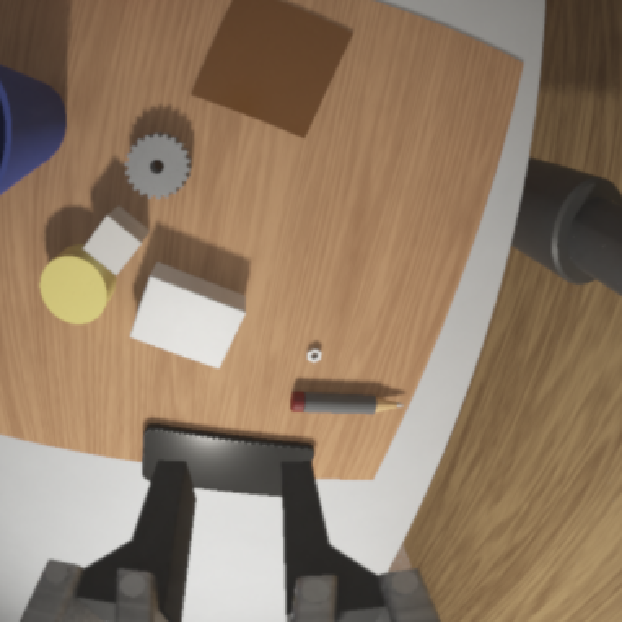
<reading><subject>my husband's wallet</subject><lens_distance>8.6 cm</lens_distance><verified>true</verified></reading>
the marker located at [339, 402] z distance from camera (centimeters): 31.7
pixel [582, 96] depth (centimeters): 43.6
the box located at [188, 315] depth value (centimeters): 25.2
